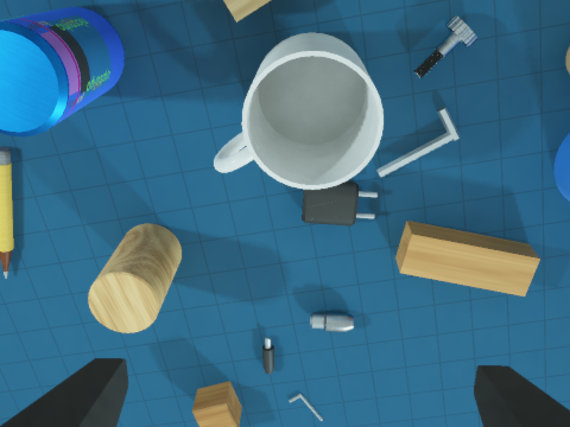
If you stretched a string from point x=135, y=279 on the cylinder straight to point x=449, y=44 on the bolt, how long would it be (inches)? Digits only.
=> 11.1
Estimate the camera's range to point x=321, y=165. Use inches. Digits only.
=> 16.5
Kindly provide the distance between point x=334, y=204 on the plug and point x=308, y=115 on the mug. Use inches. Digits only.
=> 2.9
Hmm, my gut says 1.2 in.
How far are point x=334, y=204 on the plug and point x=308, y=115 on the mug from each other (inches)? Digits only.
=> 2.9
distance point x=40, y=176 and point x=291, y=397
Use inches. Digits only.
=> 12.1
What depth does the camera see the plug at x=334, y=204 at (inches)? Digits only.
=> 18.6
